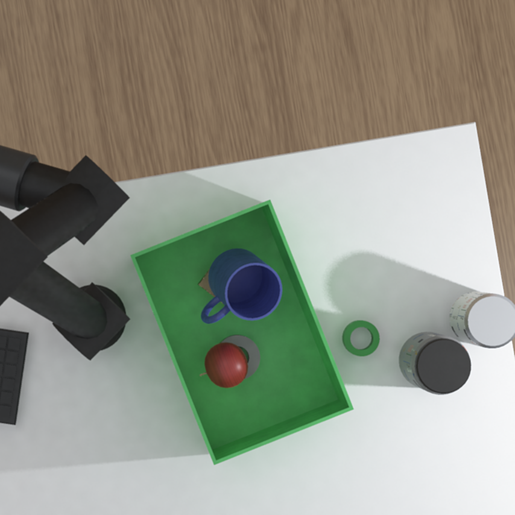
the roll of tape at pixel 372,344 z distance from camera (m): 2.3
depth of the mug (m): 2.2
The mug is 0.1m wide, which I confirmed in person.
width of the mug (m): 0.1
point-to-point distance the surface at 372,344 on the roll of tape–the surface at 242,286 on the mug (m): 0.2
